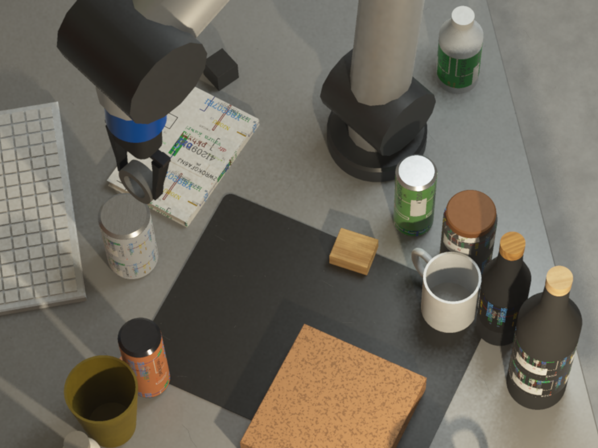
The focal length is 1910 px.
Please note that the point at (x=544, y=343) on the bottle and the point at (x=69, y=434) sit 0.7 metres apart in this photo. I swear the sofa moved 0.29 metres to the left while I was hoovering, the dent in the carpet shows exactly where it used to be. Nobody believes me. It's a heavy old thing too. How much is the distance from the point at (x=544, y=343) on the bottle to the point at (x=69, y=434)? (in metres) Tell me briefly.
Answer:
It's 0.7 metres, as stated.
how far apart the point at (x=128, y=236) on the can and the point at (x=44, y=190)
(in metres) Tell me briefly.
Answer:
I get 0.25 metres.
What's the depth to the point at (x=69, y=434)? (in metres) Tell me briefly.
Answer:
Depth: 2.77 metres.
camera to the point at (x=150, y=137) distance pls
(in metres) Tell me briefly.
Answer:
That's 2.48 metres.
